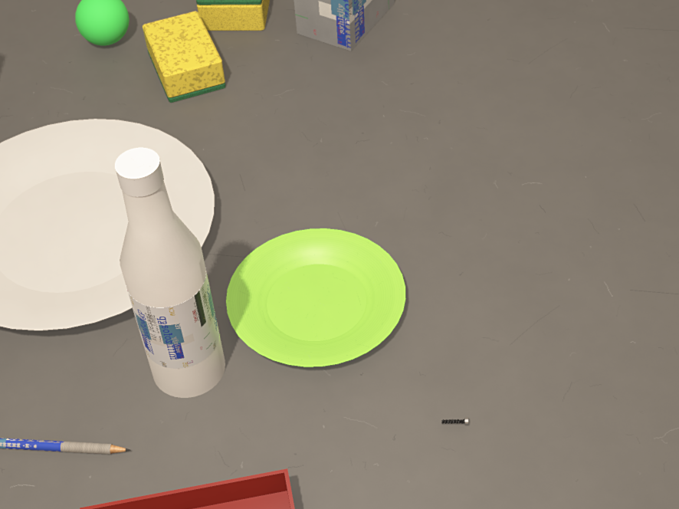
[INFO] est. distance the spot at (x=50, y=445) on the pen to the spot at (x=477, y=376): 34.1 cm
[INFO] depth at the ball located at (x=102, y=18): 116.3 cm
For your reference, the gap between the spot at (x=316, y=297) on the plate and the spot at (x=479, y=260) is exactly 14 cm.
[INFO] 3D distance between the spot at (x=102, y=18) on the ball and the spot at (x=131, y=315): 35.4 cm
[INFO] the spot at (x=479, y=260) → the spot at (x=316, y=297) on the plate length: 14 cm
